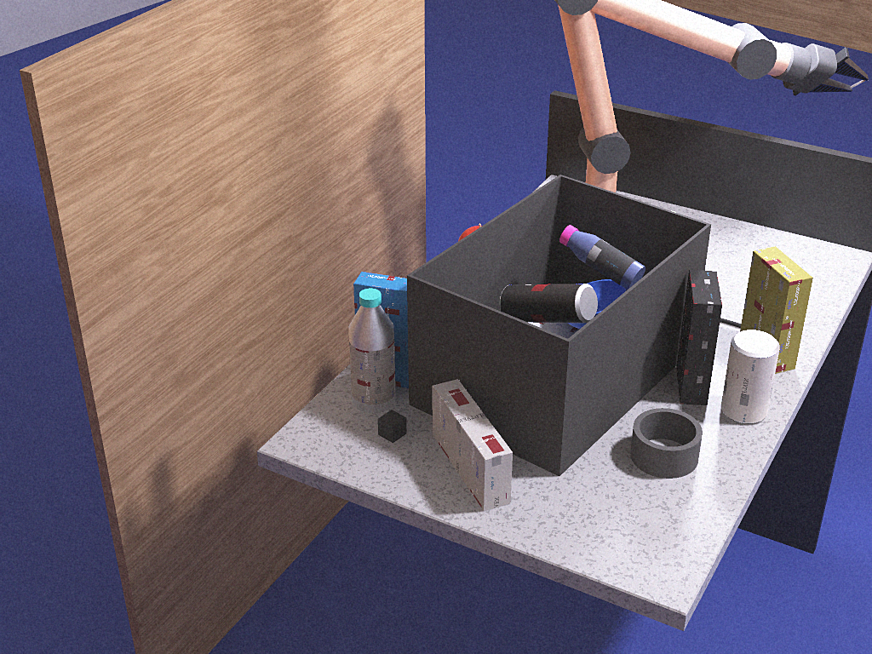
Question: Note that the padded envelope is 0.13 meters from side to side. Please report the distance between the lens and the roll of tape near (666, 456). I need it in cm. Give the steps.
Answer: True size: about 8.9 cm
Edges: (632, 438), (699, 448)
Apparent size = sqrt((699 - 632)^2 + (448 - 438)^2) = 68 px
Focal length: about 1240 px
Depth = focal length * true size / apparent size = 1240 * 8.9 / 68 = 162.3 cm
